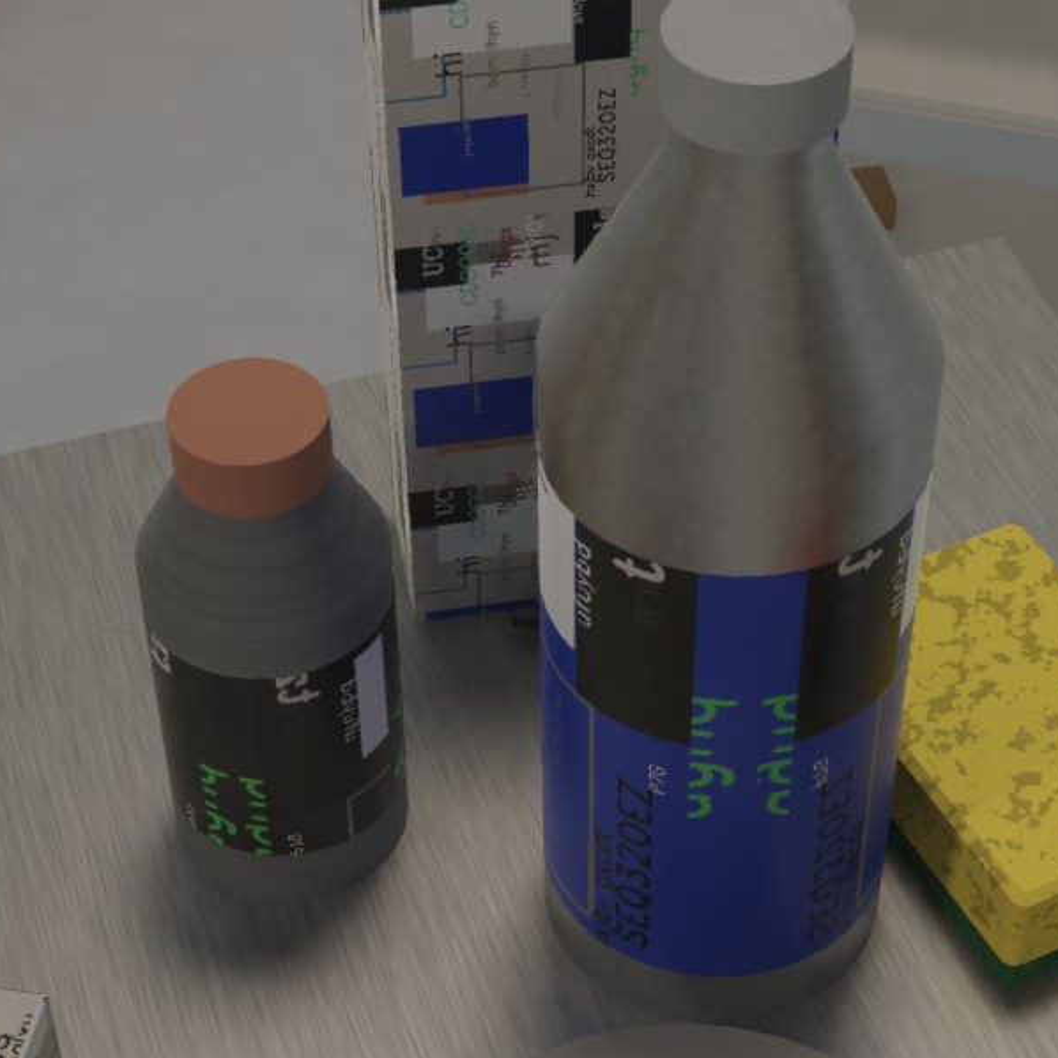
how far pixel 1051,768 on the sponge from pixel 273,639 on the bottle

0.161 meters

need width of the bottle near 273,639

0.048 meters

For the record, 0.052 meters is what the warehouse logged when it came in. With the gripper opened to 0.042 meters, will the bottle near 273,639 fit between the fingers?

No

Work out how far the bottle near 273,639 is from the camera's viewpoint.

0.571 meters

